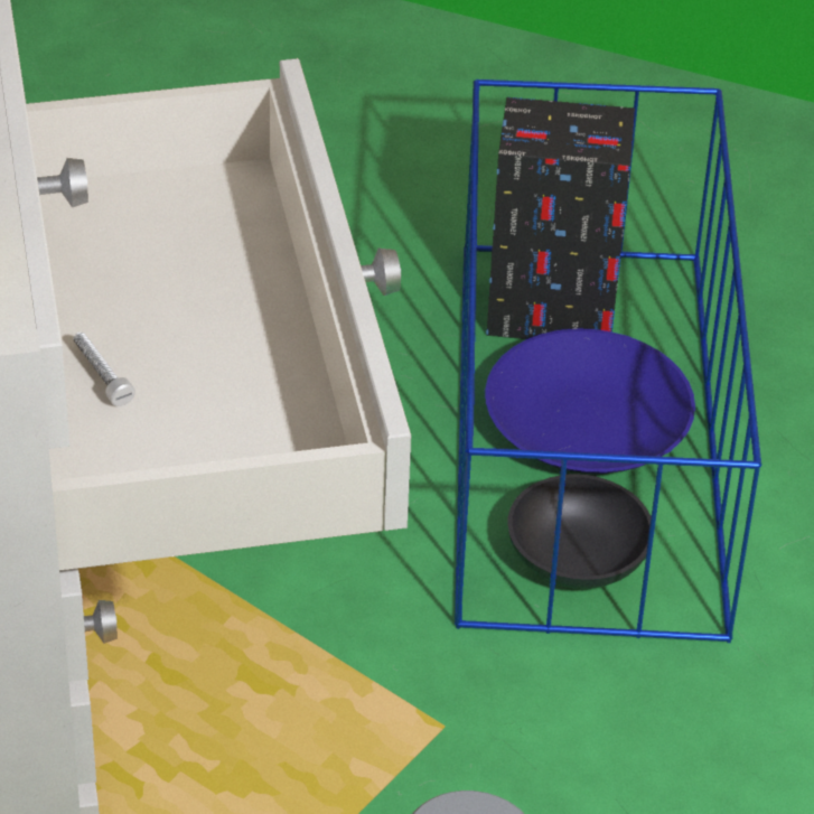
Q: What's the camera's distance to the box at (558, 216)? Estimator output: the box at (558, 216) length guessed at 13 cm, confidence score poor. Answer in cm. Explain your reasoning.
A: True size ≈ 17.6 cm
Edges: (549, 332), (569, 102)
Apparent size = sqrt((569 - 549)^2 + (332 - 102)^2) = 231 px
Focal length ≈ 2530 px
Depth = focal length * true size / apparent size = 2530 * 17.6 / 231 = 192.8 cm
